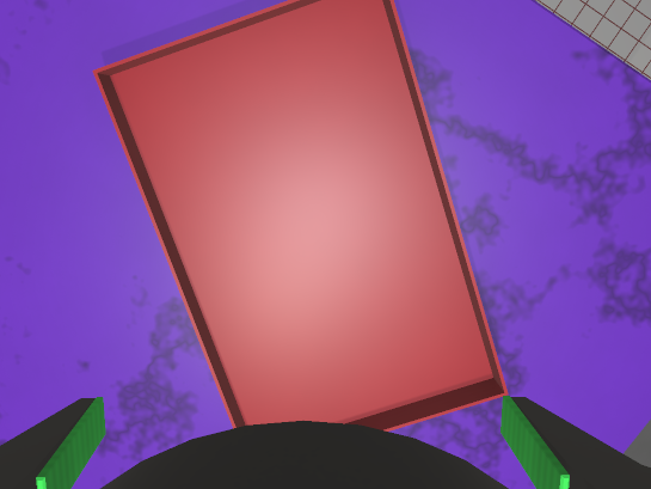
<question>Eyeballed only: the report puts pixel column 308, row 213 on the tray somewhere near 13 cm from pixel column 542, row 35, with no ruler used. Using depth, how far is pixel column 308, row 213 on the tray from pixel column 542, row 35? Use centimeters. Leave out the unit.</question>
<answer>17.6</answer>
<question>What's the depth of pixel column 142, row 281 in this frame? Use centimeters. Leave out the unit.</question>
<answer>37.9</answer>
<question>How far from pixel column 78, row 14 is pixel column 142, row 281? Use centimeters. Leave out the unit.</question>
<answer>16.6</answer>
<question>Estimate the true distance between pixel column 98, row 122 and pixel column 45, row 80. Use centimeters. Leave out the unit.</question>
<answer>3.9</answer>
